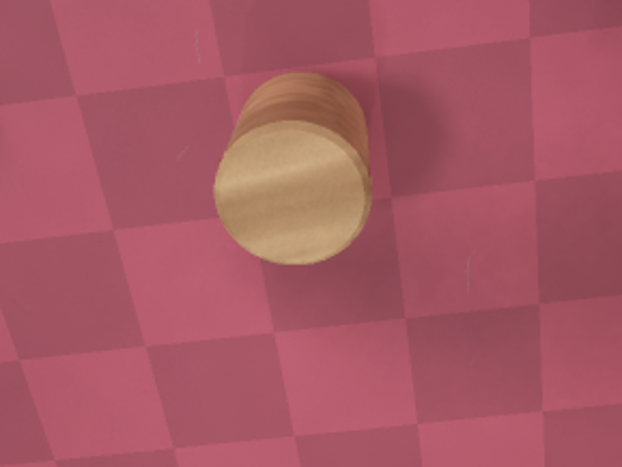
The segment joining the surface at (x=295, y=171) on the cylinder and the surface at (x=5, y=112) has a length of 7.7 cm.
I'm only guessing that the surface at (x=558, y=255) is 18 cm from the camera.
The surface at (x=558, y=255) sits 18.7 cm from the camera.
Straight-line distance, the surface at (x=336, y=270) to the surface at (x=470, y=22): 6.7 cm.
